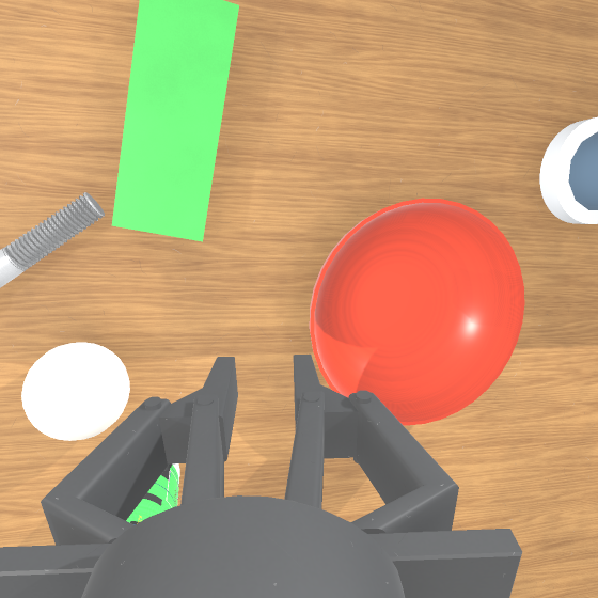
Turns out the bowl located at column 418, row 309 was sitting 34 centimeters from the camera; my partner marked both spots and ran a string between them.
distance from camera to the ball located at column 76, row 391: 25 centimeters
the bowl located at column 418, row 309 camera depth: 34 centimeters
